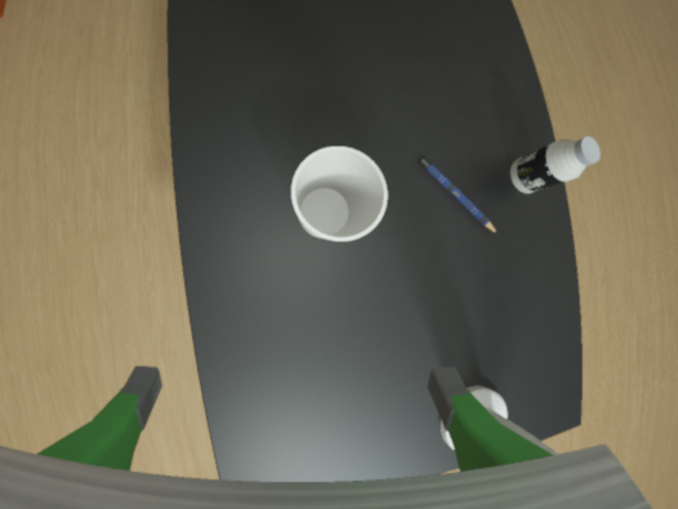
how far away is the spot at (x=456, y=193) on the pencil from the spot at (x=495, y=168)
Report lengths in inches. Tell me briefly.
Just about 3.1 inches.
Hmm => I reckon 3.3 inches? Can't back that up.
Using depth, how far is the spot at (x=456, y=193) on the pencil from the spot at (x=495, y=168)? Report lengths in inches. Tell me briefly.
About 3.1 inches, straight-line.
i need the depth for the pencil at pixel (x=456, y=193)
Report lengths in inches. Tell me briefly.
Maybe 19.2 inches.
